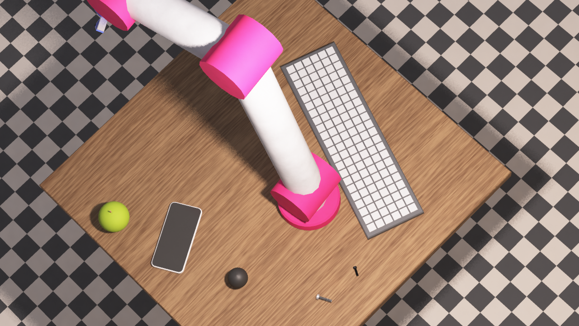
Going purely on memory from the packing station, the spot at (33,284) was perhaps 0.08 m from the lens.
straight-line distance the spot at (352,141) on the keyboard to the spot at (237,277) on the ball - 0.39 m.
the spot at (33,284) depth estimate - 4.15 m.
